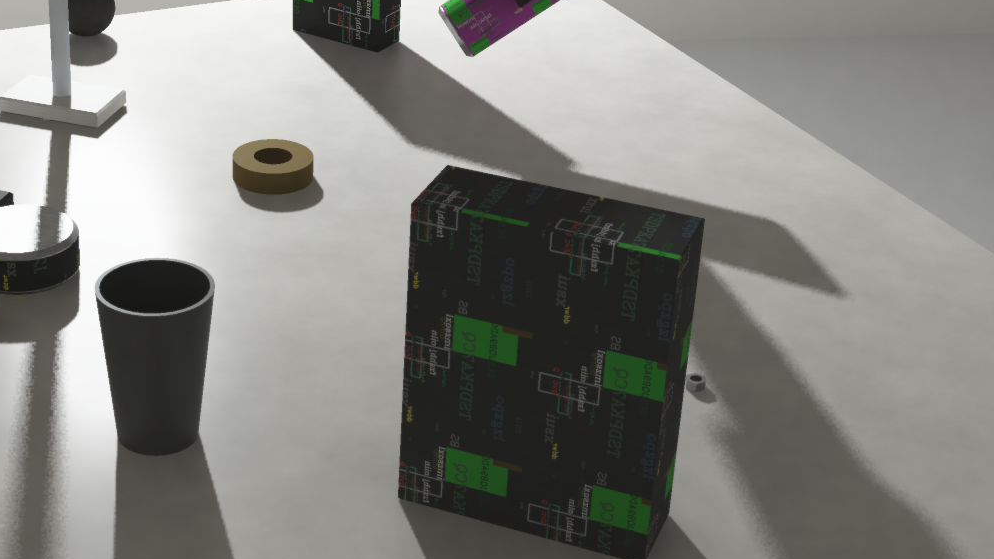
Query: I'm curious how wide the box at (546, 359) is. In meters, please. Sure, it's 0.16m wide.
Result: 0.16m.
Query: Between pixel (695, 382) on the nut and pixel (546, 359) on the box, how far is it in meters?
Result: 0.23m.
